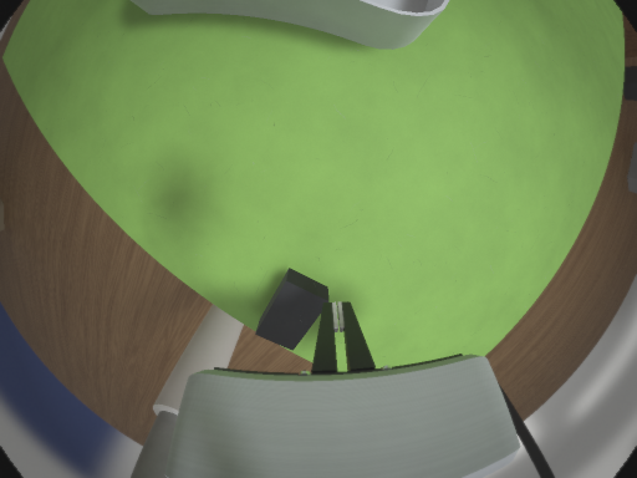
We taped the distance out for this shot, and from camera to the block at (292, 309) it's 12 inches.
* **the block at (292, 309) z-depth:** 12 inches.
